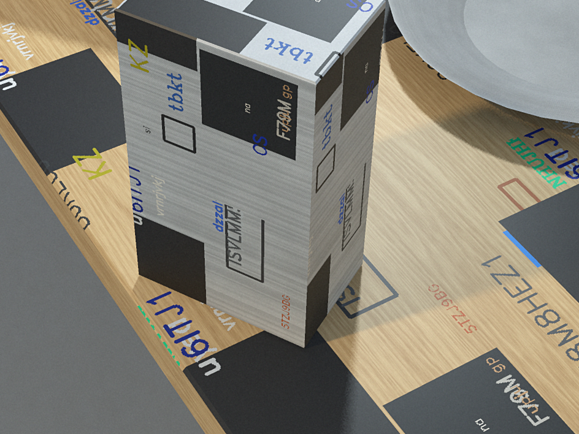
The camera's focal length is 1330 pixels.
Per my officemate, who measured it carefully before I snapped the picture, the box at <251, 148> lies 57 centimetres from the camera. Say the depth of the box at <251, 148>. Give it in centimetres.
57 cm.
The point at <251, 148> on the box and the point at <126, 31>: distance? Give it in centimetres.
7.2 cm.
